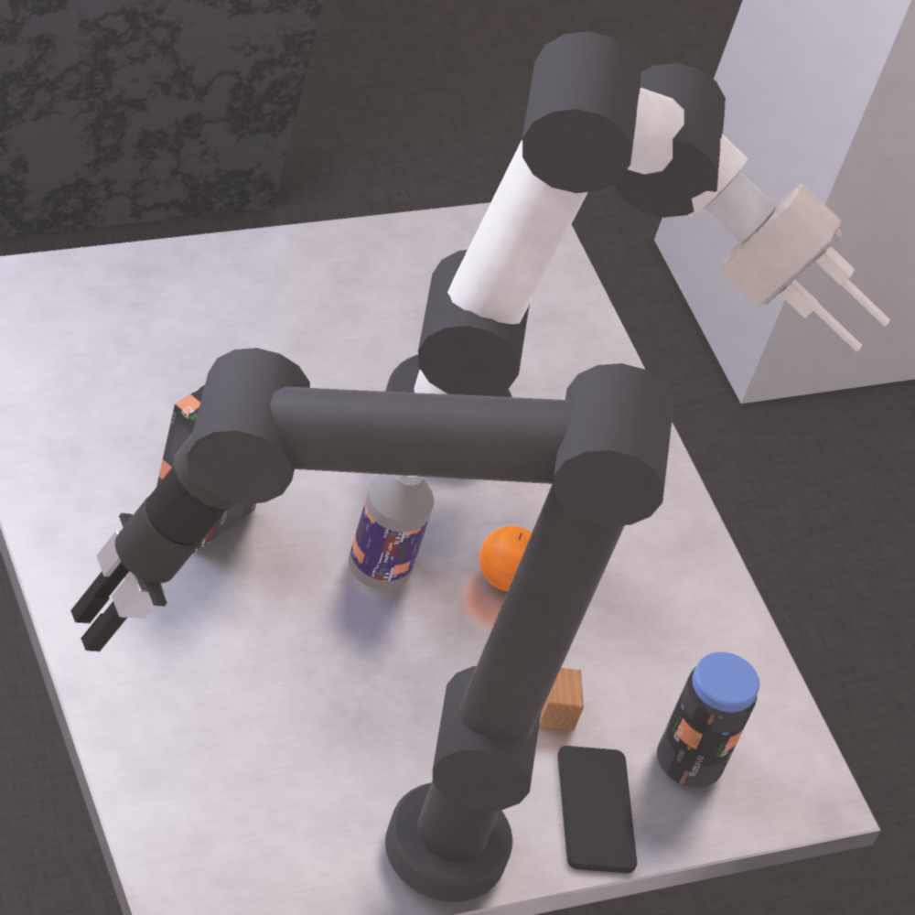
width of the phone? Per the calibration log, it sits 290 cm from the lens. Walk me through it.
Distance from the camera: about 290.0 cm (as stated)
Edge pixels: (563, 812), (630, 806)
Apparent size = sqrt((630 - 563)^2 + (812 - 806)^2) = 67 px
Focal length: about 3120 px
True size = distance from the camera * apparent size / focal length = 290.0 * 67 / 3120 = 6.2 cm
